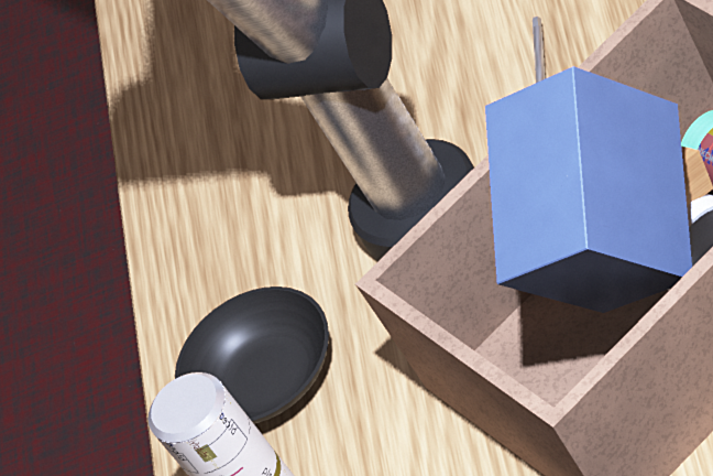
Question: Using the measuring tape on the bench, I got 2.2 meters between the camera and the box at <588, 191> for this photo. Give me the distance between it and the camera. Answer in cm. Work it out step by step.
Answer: Distance = 220.0 cm (your figure)
No estimate is needed, so the answer is 220.0 cm.
